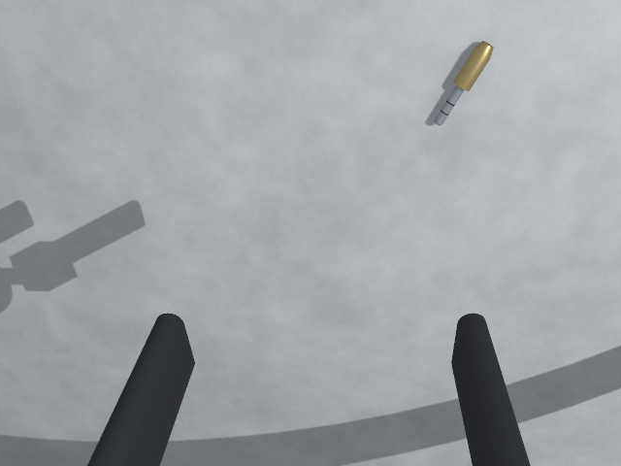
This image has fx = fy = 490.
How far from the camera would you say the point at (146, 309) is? 19.3 inches
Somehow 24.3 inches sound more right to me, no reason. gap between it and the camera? 19.3 inches
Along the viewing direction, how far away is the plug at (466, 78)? 12.5 inches
